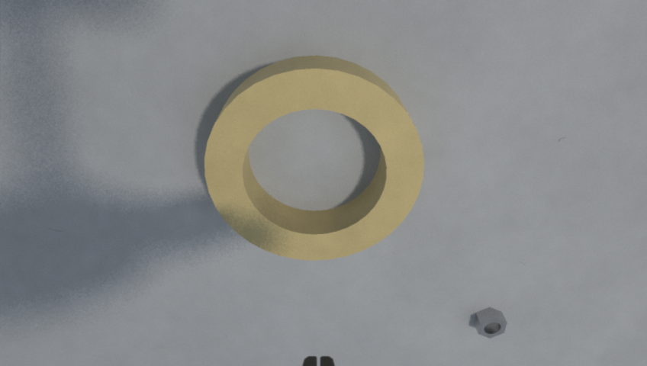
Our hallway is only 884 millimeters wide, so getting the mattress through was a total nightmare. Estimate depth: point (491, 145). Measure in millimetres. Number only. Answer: 241
